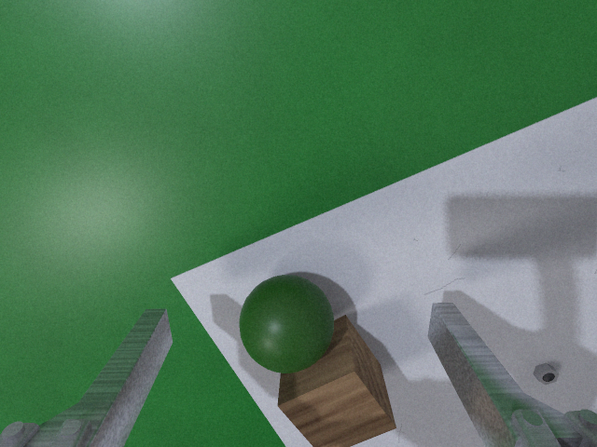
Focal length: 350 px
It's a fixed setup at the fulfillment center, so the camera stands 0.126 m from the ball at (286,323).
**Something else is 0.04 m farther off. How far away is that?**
0.166 m

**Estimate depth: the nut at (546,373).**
about 0.175 m

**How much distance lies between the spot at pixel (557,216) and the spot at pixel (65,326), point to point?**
about 0.229 m

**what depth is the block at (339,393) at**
about 0.138 m

